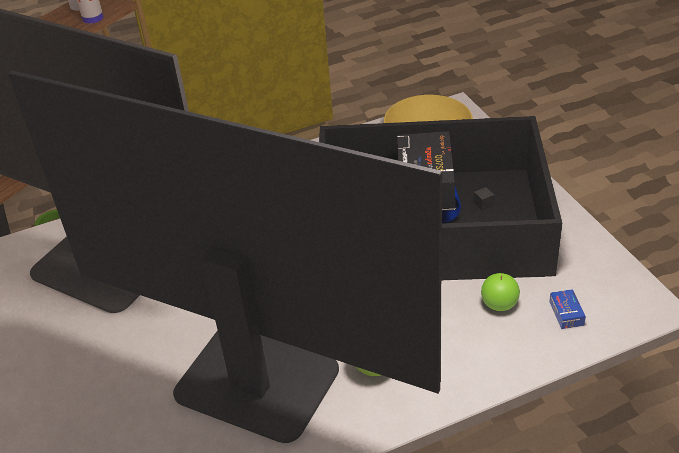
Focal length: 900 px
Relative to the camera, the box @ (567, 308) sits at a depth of 1438 mm.
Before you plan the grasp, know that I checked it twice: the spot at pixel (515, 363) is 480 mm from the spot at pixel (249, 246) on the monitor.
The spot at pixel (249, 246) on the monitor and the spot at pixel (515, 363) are 480 mm apart.
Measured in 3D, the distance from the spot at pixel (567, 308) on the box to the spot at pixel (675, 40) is 2328 mm.
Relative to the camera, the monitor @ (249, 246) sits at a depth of 1188 mm.
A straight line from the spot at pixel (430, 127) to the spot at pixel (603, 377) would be 940 mm long.
